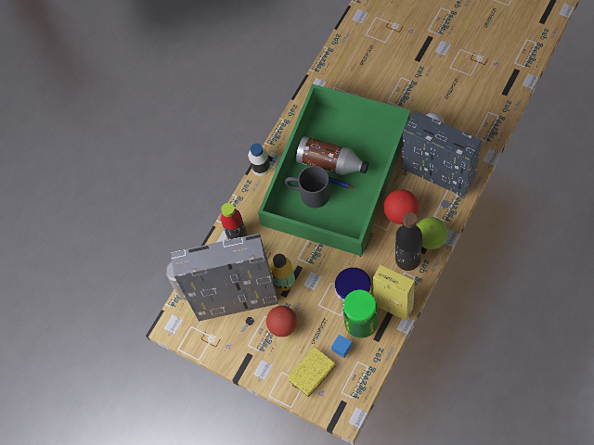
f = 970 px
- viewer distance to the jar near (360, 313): 7 feet
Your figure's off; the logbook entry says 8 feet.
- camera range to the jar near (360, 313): 8 feet
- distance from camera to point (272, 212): 9 feet
